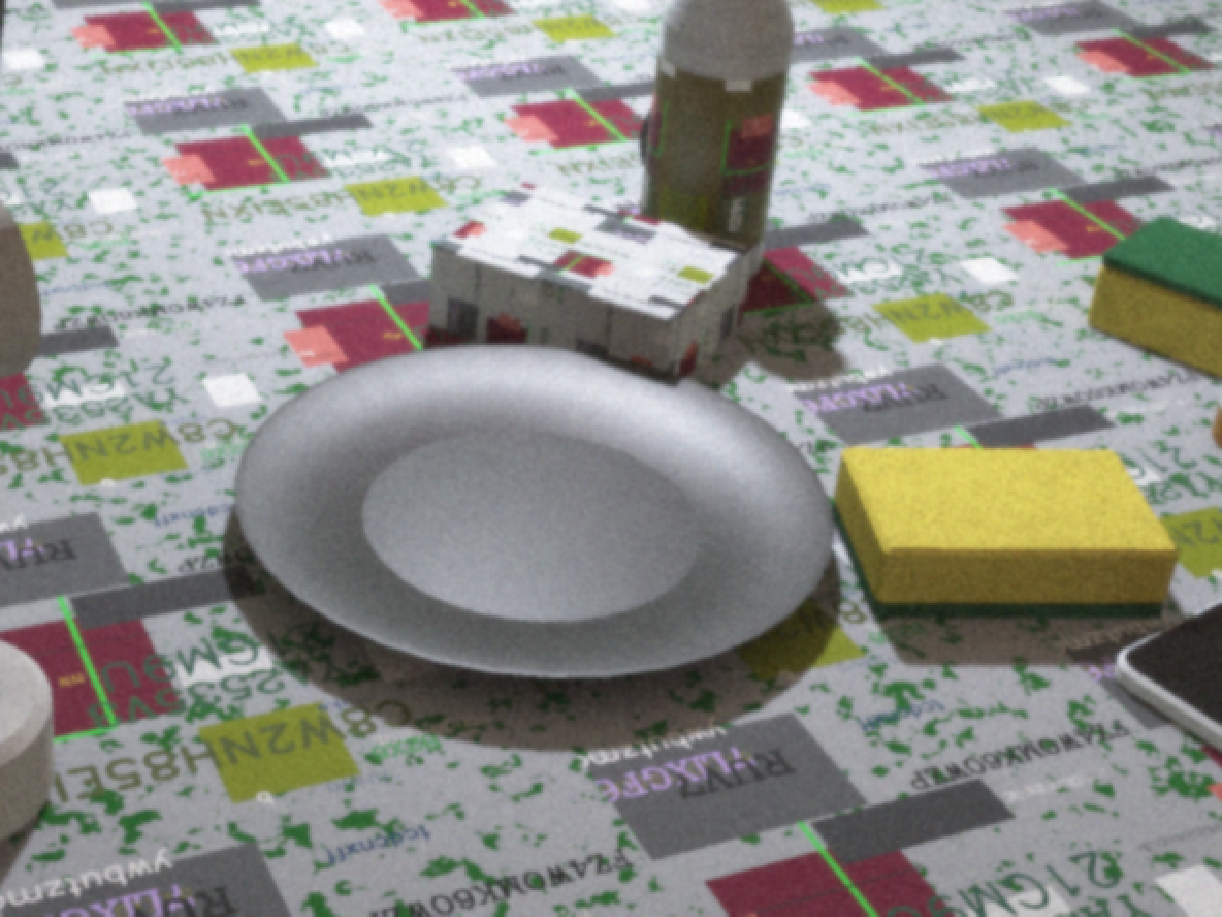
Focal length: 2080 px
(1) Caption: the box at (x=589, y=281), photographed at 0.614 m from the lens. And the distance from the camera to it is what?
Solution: 0.614 m
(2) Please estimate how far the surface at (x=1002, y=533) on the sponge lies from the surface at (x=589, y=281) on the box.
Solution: Roughly 0.151 m
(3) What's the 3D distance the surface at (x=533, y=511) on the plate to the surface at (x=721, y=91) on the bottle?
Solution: Roughly 0.166 m
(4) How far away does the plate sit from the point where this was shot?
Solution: Roughly 0.552 m
